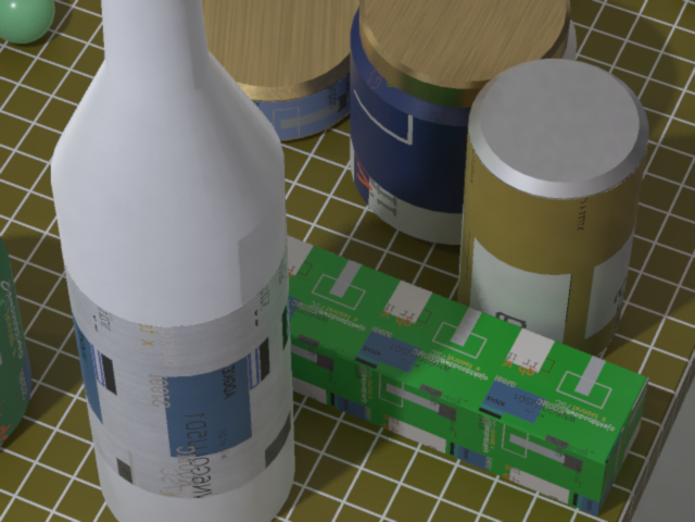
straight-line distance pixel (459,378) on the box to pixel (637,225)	134mm.
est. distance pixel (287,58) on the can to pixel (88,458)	193mm.
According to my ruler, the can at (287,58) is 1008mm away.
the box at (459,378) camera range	908mm.
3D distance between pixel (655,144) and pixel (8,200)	275mm.
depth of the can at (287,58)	1008mm.
